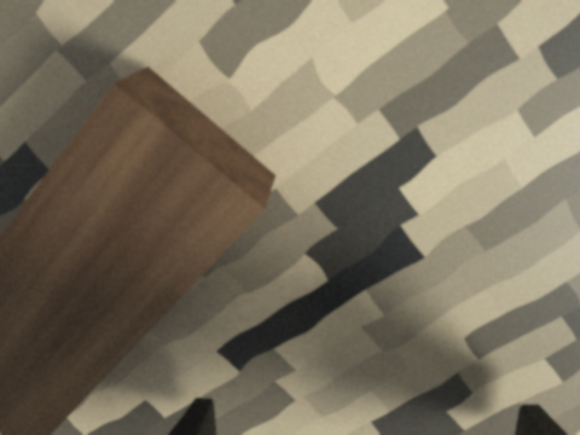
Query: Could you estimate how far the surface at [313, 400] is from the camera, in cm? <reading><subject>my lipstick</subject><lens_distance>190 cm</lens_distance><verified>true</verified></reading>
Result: Around 16.5 cm.
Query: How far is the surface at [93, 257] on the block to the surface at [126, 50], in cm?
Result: The distance is about 4.7 cm.
